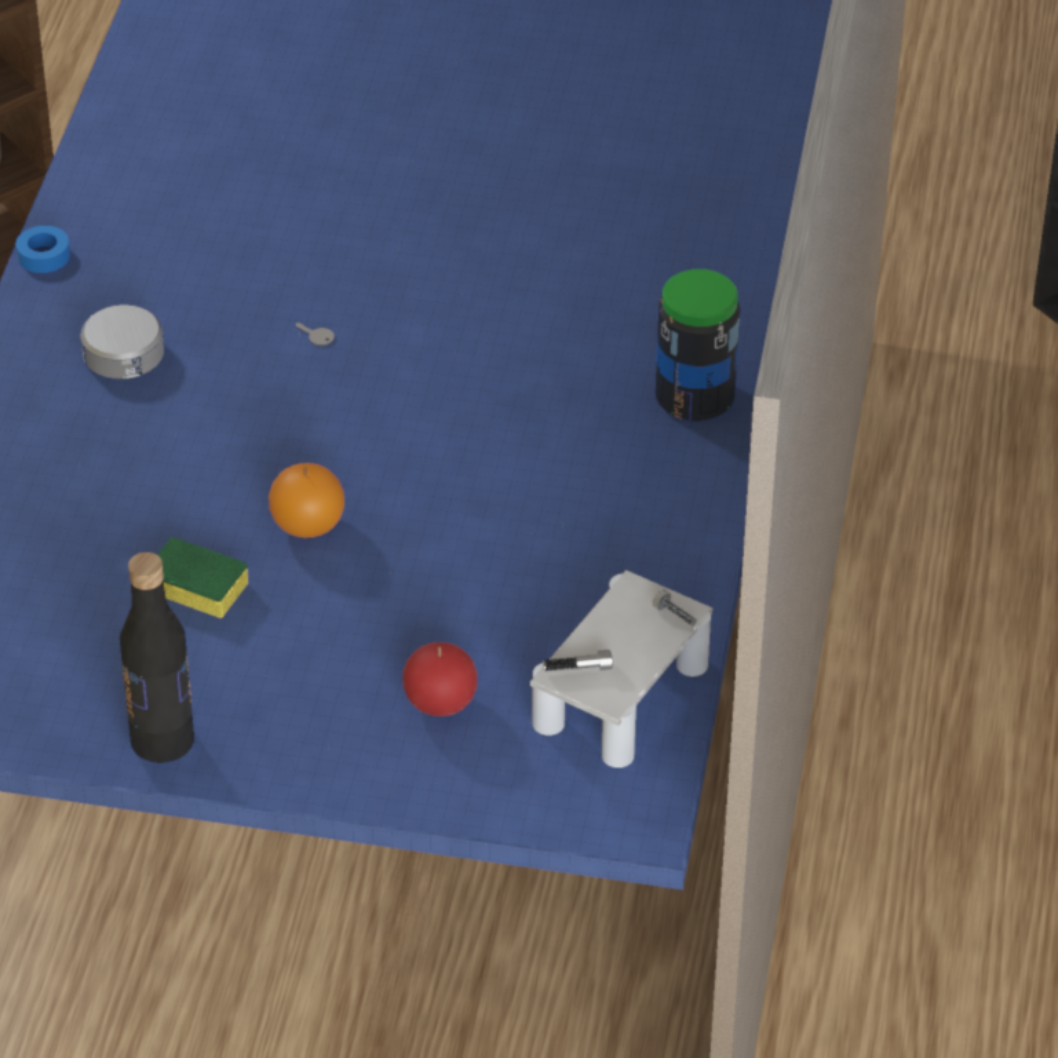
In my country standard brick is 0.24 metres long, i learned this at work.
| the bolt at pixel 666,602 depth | 3.35 metres |
